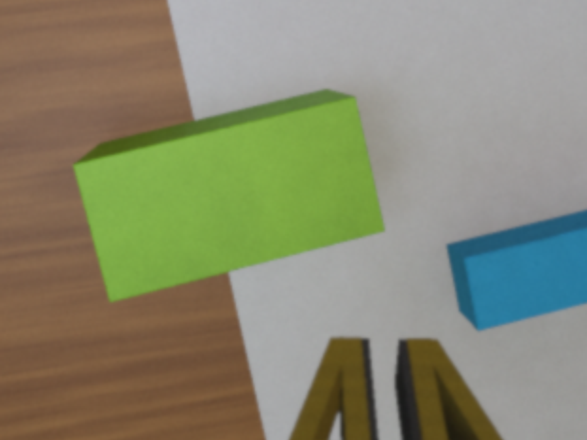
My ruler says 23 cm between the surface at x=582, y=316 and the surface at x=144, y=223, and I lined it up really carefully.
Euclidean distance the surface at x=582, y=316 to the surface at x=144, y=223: 23 cm.
